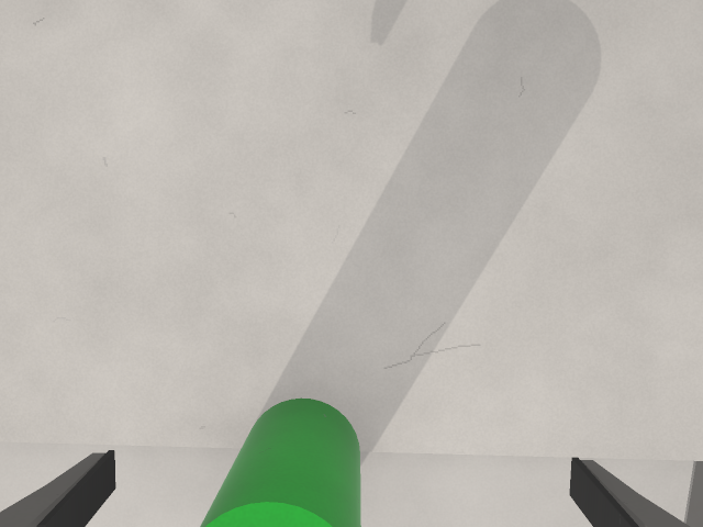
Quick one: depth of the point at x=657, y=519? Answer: 100 mm.
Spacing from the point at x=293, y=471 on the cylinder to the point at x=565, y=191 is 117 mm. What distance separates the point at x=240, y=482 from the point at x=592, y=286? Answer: 121 mm.
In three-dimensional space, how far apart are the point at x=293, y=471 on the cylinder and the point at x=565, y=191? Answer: 117 mm.
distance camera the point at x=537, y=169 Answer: 187 mm.
